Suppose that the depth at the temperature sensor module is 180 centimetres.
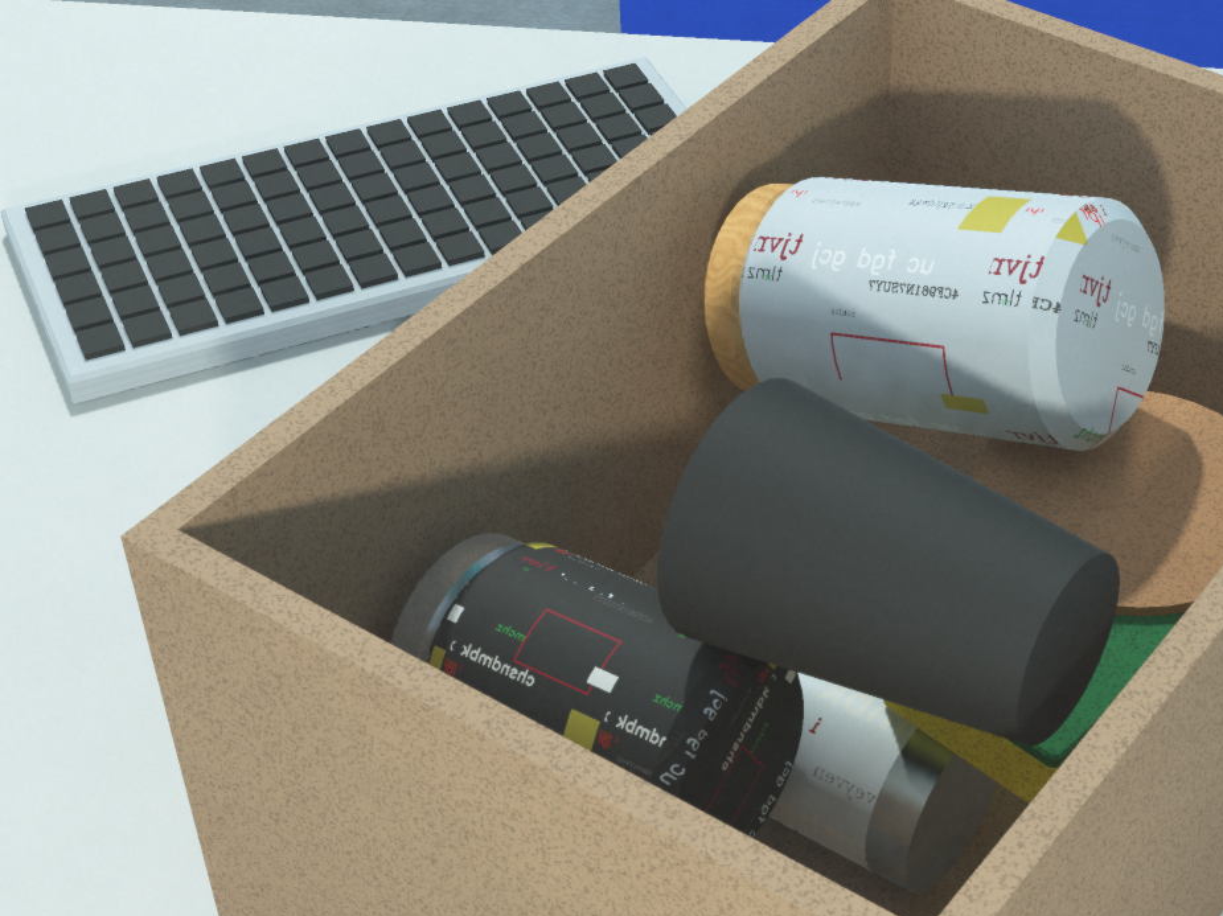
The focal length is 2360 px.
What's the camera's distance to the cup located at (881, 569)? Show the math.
Real size ≈ 6.7 cm
Edge pixels: (850, 688), (927, 455)
Size in the image = √((927 - 850)² + (688 - 455)²) = 245 px
Distance from the camera = focal length · real size / size in the image = 2360 · 6.7 / 245 = 64.5 cm
